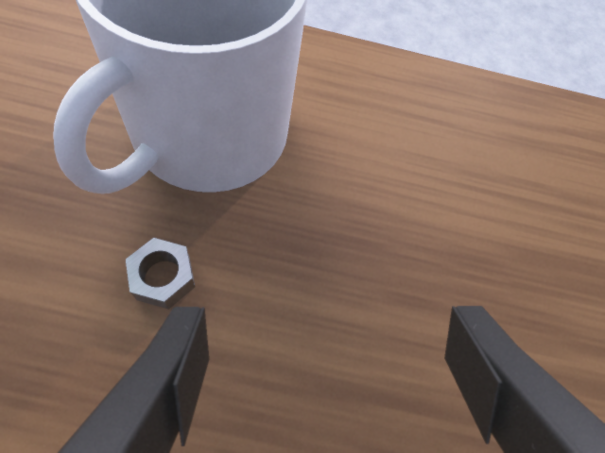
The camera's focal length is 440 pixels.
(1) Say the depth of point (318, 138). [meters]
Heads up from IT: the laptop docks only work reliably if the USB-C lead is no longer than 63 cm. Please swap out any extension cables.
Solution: 0.245
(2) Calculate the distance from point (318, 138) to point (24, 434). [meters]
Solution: 0.188
